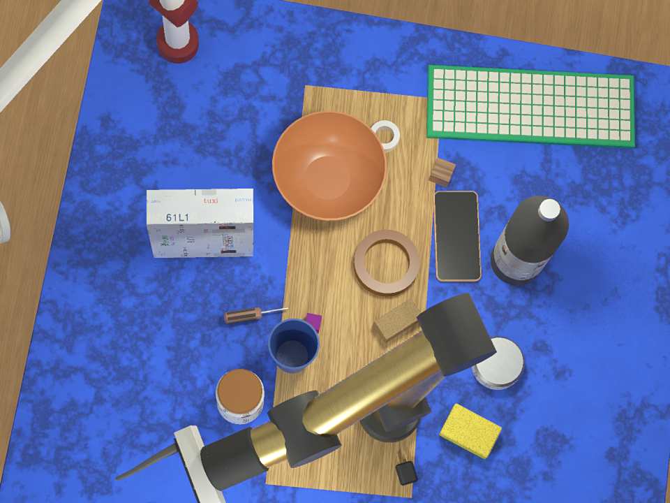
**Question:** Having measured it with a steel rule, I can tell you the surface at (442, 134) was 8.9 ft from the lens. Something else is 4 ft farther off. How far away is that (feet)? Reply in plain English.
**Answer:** That comes to 12.9 ft.

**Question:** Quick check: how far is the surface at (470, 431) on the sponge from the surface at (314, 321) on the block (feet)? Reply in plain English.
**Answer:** In the real scene, the surface at (470, 431) on the sponge and the surface at (314, 321) on the block are separated by 1 ft, point to point.

